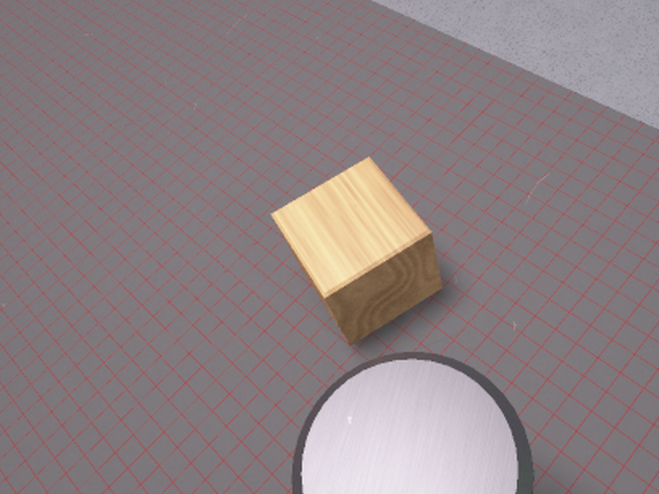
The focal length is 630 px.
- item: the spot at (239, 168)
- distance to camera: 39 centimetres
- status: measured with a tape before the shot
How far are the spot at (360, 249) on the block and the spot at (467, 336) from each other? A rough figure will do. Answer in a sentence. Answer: As the crow flies, the spot at (360, 249) on the block to the spot at (467, 336) is 7 centimetres.
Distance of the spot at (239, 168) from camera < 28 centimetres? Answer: no
